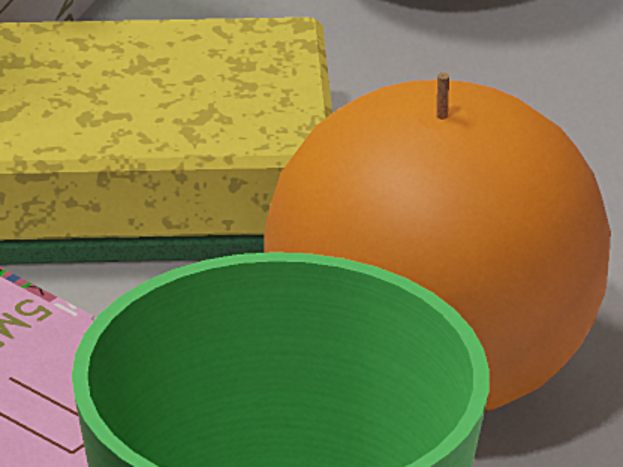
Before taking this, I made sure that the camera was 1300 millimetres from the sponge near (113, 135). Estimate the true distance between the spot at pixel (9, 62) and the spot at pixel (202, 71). approx. 54 millimetres
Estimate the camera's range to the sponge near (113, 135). 1300 millimetres
